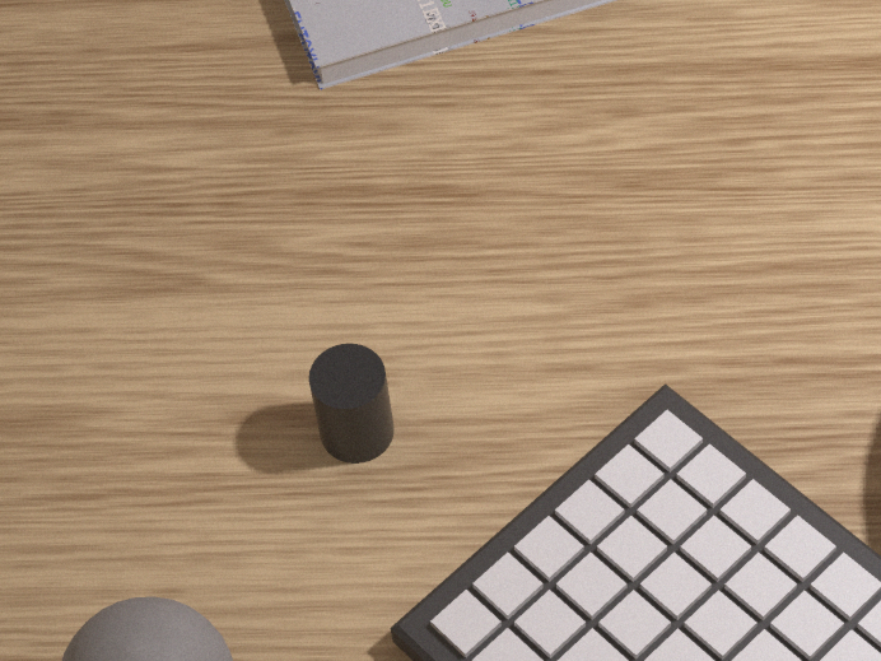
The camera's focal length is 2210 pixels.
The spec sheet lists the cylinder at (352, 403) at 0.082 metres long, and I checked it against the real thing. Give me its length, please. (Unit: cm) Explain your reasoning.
Physical size ≈ 8.2 cm, as given
Answer: 8.2 cm
